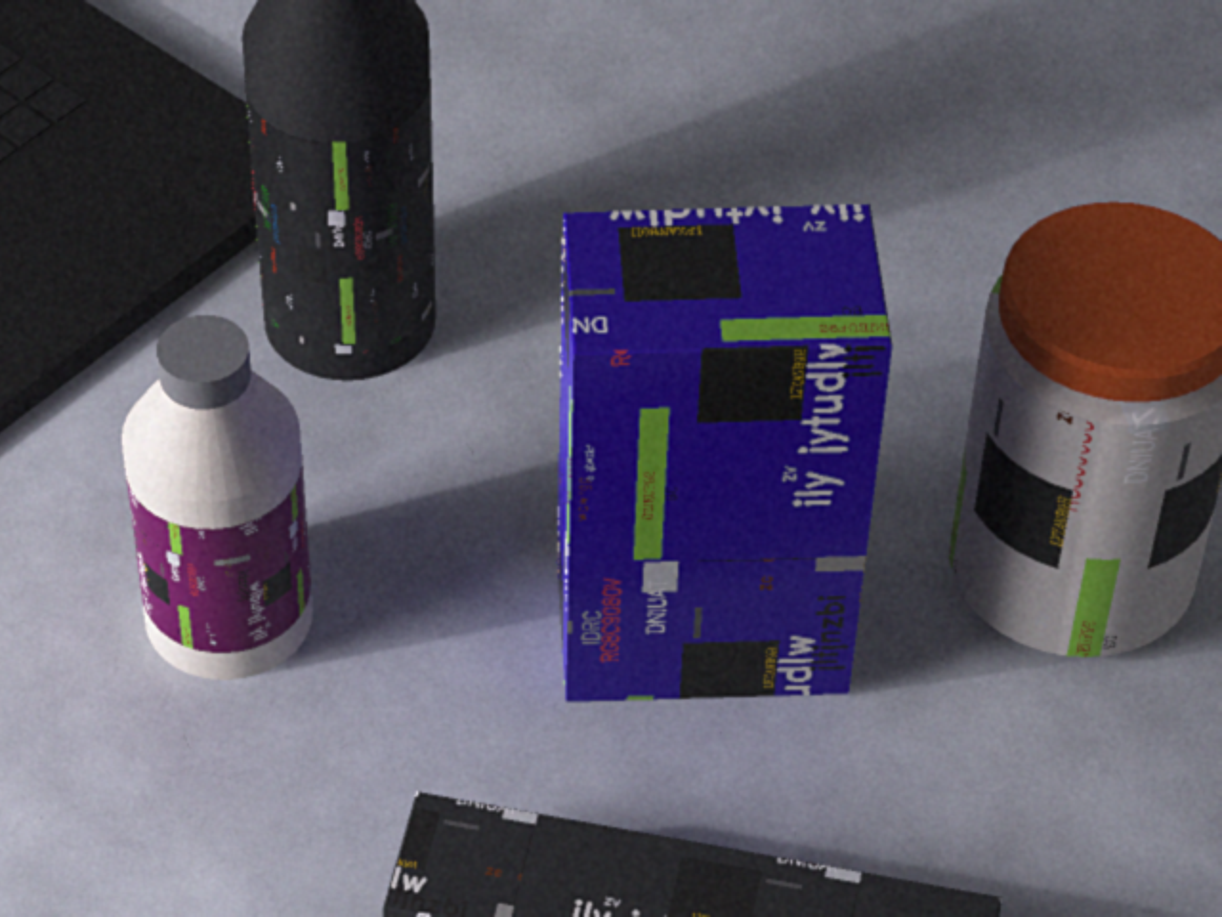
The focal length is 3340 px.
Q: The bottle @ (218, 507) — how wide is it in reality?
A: 5.8 centimetres
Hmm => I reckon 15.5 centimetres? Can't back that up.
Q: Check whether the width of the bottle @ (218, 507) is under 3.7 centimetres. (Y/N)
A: N
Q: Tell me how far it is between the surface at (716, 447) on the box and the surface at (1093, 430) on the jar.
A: 12.3 centimetres
